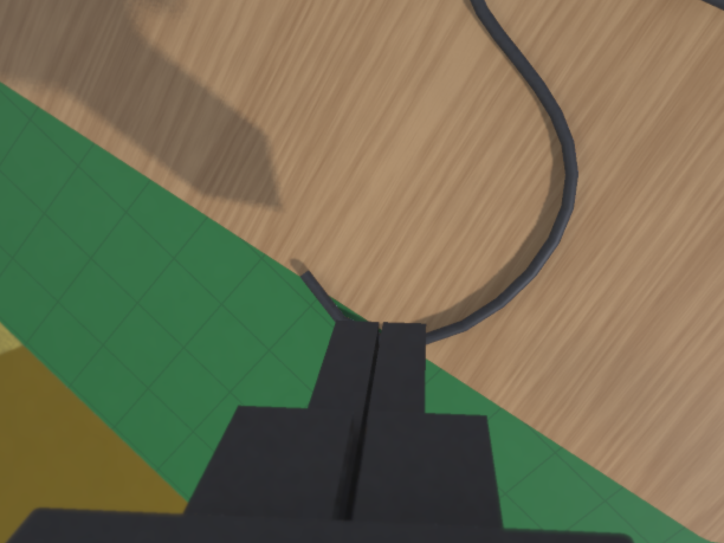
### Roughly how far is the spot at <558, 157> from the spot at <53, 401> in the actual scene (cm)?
63 cm

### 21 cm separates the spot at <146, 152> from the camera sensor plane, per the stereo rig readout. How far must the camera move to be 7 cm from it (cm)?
14 cm

